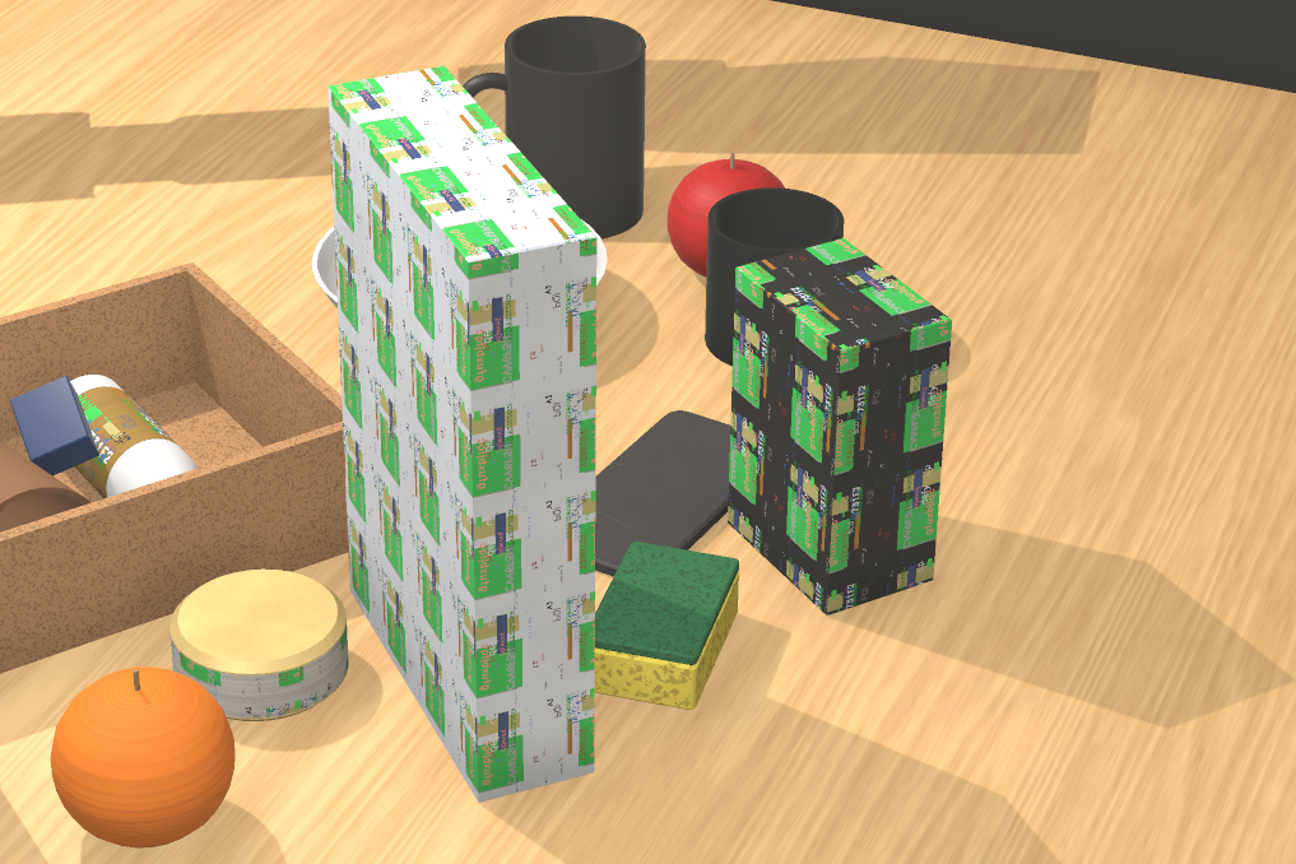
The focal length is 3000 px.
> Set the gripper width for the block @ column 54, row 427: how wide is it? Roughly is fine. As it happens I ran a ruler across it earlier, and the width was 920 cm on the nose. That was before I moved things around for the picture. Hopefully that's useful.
Roughly 3 cm. The 920 cm figure must have the wrong number or unit.
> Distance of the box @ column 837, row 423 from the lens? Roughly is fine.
about 145 cm
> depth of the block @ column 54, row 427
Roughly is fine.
about 153 cm
